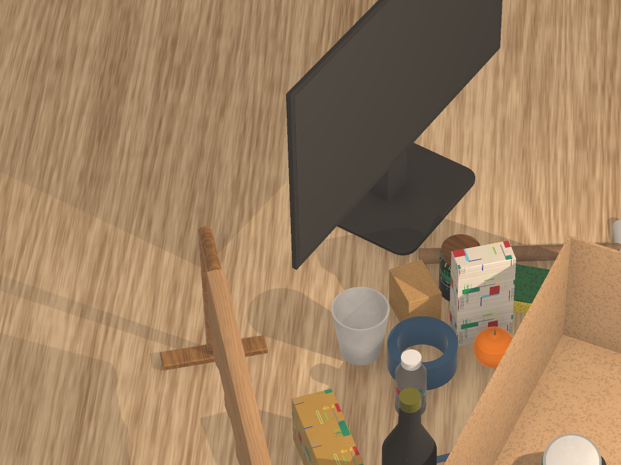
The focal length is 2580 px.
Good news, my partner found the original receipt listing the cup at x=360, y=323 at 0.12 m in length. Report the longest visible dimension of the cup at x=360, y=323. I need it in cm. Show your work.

Actual span: about 12.0 cm, as given
So the length is 12.0 cm.
